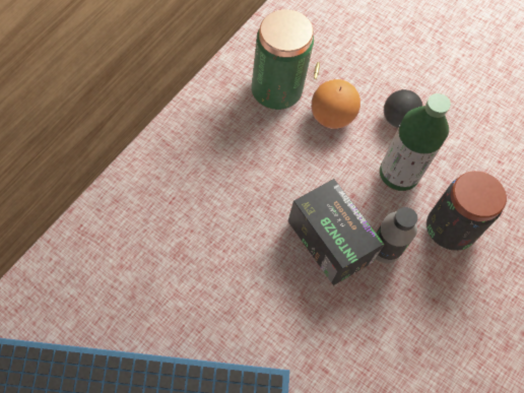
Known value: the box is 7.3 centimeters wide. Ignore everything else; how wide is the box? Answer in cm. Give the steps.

True size ≈ 7.3 cm (your figure)
So the width is 7.3 cm.
